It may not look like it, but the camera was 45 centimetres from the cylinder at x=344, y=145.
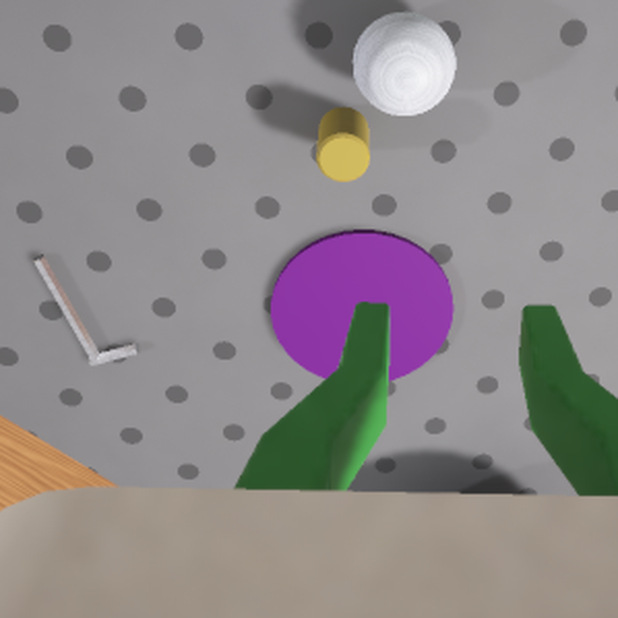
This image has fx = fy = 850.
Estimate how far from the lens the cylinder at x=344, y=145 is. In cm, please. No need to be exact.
45 centimetres

